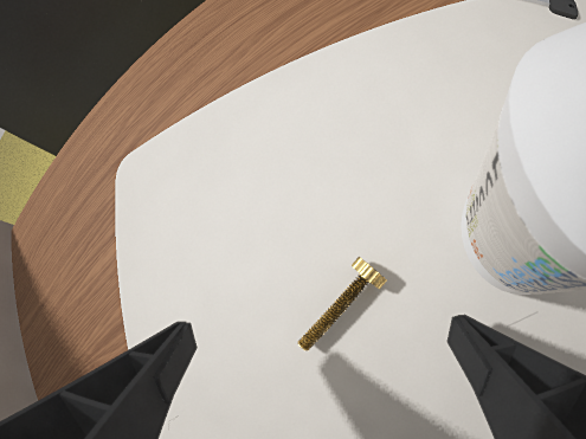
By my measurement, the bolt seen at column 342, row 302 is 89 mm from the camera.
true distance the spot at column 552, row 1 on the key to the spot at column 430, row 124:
99 mm
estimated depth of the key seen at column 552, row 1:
85 mm
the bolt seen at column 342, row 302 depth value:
89 mm
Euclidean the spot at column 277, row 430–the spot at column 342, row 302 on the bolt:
53 mm
